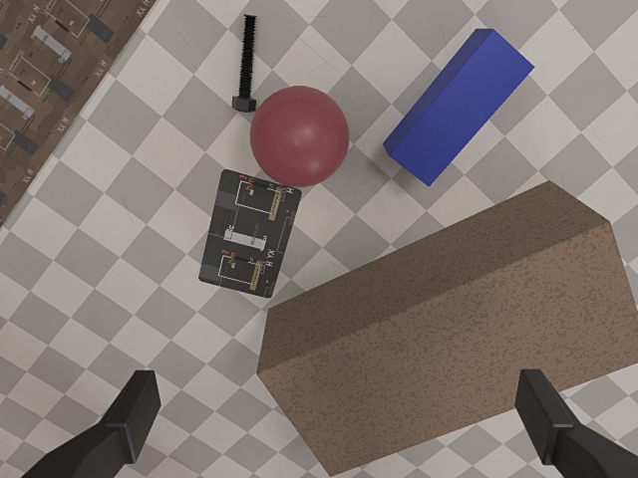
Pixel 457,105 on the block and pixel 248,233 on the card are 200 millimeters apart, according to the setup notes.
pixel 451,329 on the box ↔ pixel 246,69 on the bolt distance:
243 millimeters.
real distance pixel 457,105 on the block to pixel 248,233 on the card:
200 millimeters.
